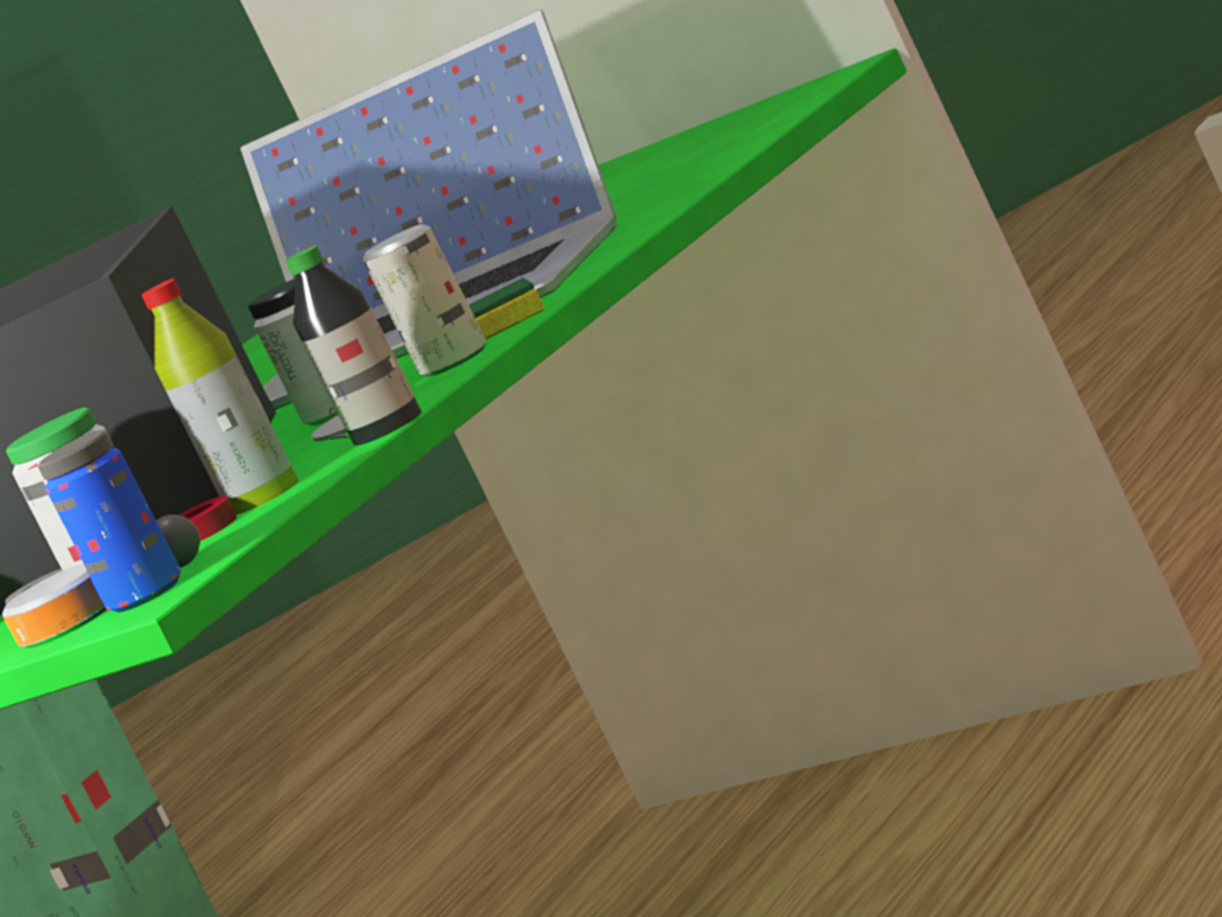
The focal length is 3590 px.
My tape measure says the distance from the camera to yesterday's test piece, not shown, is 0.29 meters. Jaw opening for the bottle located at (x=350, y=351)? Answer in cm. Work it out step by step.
Depth ≈ 297.9 cm
Opposite edges: (311, 359), (379, 325)
Size in pixels = sqrt((379 - 311)^2 + (359 - 325)^2) = 76 px
Actual size = depth * size in pixels / focal length = 297.9 * 76 / 3590 = 6.3 cm
